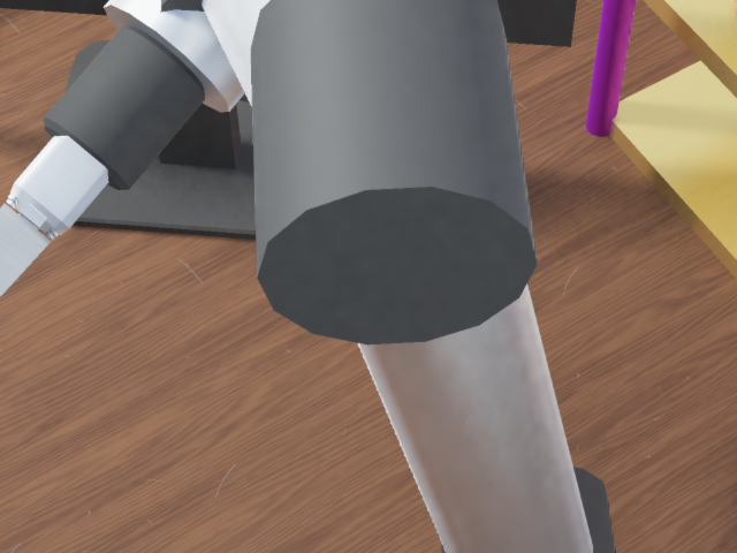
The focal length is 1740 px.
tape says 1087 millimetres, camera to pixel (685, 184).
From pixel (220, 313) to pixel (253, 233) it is 58 millimetres.
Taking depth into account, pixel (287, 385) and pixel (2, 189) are 236 millimetres apart.
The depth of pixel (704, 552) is 965 millimetres.
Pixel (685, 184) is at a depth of 1087 millimetres.
